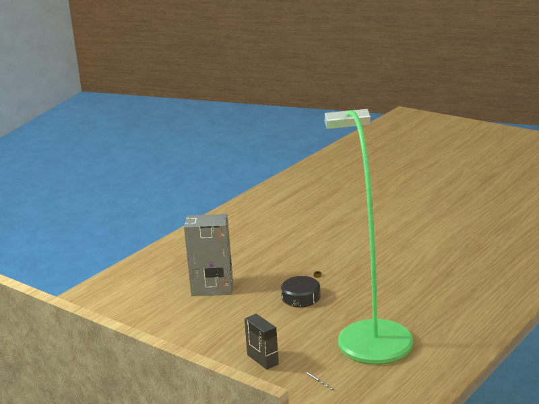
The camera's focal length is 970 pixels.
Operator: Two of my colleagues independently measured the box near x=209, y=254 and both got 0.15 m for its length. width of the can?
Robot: 0.07 m.
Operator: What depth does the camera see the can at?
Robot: 1.71 m.
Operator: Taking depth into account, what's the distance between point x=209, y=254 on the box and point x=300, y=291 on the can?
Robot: 0.18 m.
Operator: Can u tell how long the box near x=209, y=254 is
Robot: 0.15 m.
